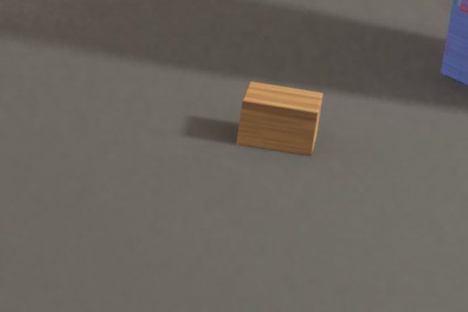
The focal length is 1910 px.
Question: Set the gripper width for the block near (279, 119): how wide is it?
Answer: Roughly 3.2 cm

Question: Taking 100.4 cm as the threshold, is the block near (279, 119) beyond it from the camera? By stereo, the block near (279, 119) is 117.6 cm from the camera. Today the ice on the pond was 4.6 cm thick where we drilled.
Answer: Yes

